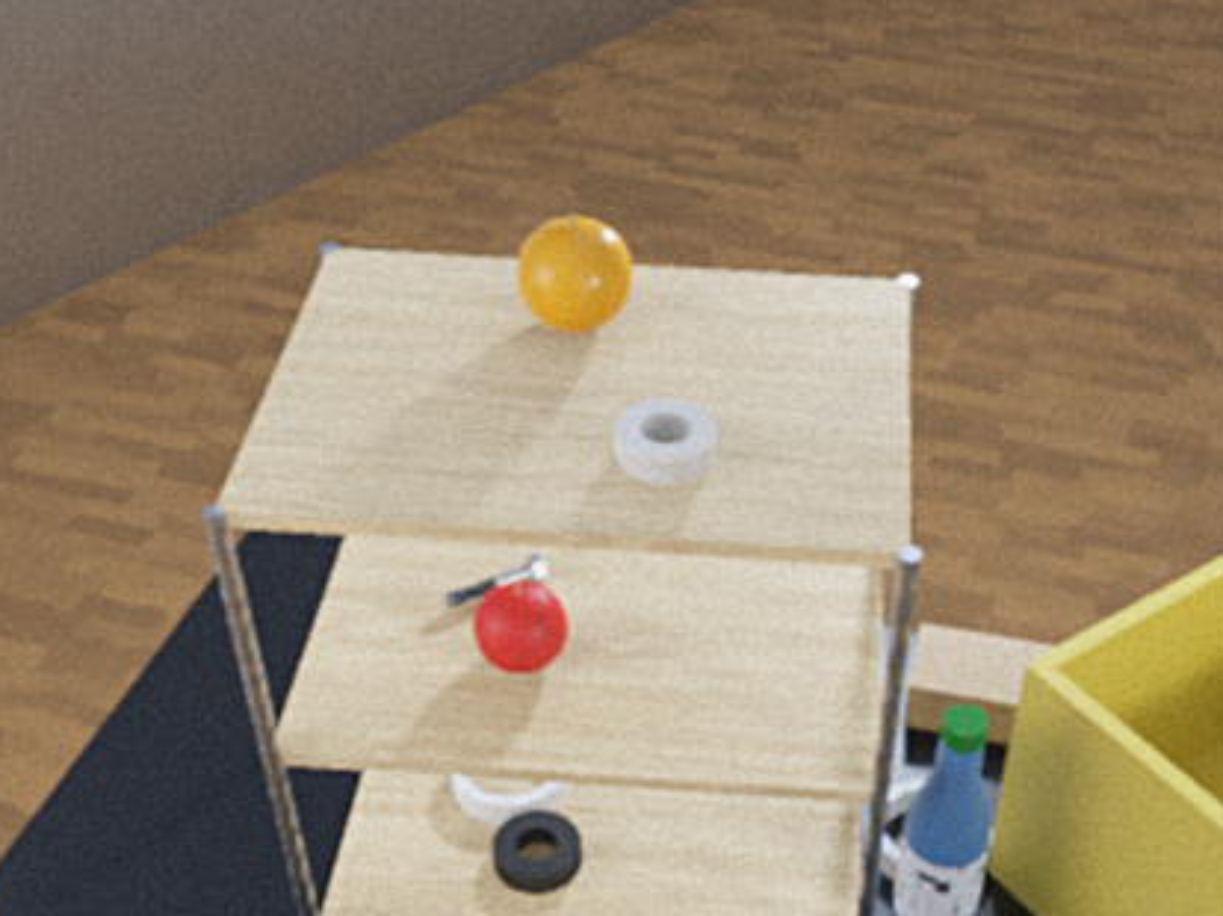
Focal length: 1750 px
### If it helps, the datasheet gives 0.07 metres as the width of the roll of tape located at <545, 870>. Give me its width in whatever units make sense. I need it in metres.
0.07 metres

